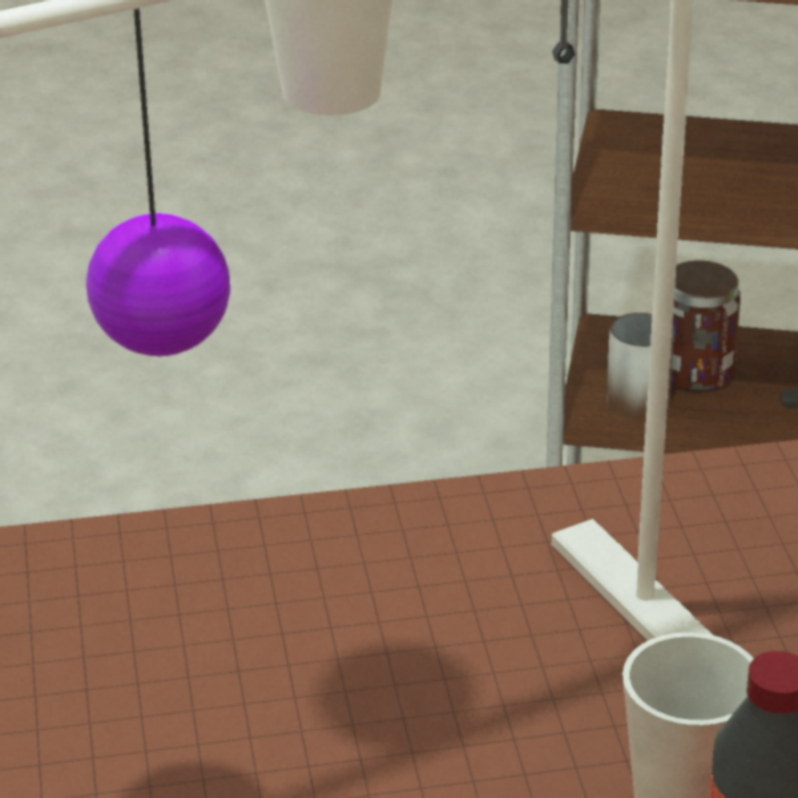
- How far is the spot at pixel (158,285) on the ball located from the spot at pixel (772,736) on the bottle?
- About 35.3cm.
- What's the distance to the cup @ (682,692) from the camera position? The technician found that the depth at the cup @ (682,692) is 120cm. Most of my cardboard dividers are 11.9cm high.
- 120cm.
